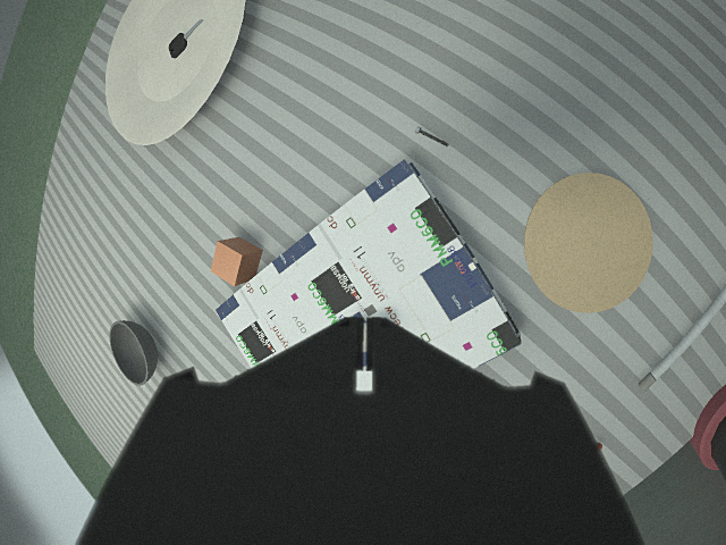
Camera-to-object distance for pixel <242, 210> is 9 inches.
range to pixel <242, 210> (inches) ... 9
